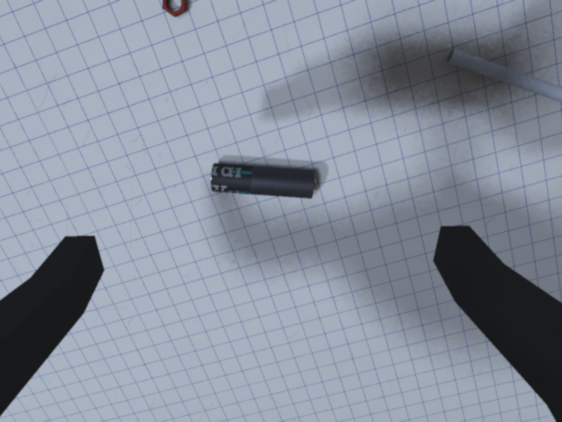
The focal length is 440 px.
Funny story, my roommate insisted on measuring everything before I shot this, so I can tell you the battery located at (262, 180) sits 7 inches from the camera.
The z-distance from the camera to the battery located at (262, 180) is 7 inches.
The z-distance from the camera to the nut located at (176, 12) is 6.5 inches.
